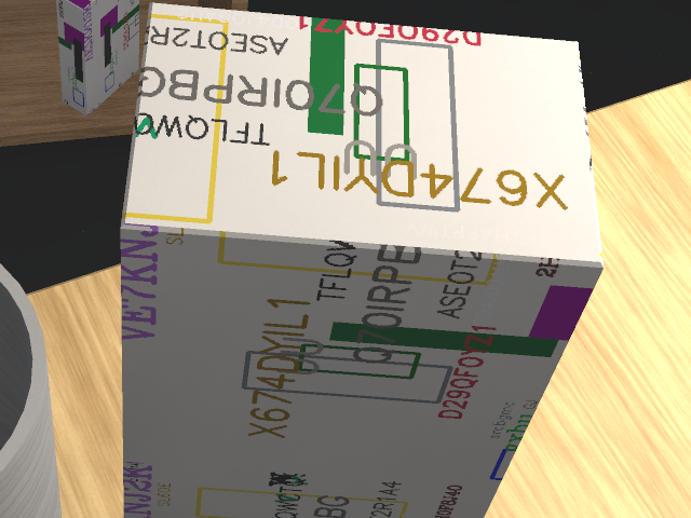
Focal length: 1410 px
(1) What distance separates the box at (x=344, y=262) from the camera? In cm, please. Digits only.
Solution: 28.1
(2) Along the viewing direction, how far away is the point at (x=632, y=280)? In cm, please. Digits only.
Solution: 48.1
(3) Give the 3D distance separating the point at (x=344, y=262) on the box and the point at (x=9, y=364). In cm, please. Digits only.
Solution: 11.3
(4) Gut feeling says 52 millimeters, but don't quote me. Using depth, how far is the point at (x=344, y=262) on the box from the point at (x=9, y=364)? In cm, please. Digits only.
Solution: 11.3
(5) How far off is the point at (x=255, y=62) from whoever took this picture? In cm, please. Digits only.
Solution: 30
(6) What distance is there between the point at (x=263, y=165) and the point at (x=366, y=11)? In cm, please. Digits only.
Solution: 156
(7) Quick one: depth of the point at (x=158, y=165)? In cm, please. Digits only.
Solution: 28.1
